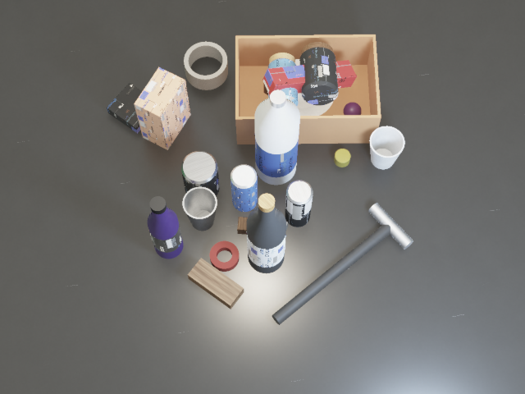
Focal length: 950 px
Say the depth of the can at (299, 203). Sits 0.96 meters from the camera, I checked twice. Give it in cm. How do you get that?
Depth = 96.0 cm, as given
Answer: 96.0 cm
